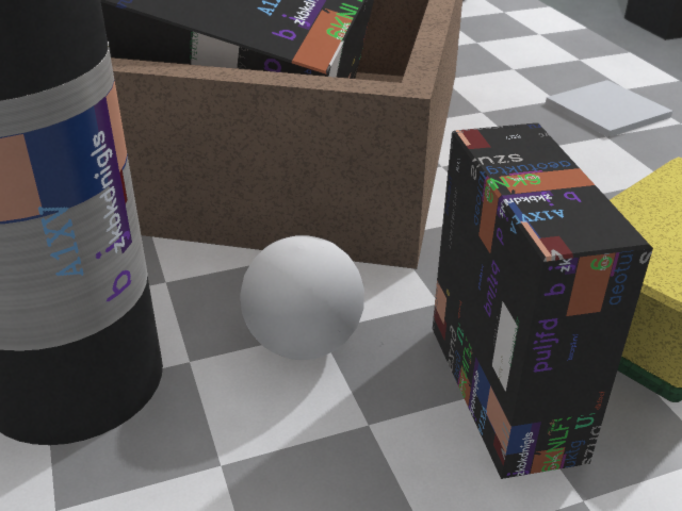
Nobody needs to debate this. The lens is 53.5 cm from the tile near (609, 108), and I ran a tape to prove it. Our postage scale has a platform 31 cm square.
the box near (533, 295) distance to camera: 24 cm
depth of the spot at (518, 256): 24.8 cm
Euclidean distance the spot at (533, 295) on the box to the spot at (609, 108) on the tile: 33.9 cm
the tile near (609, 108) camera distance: 53.5 cm
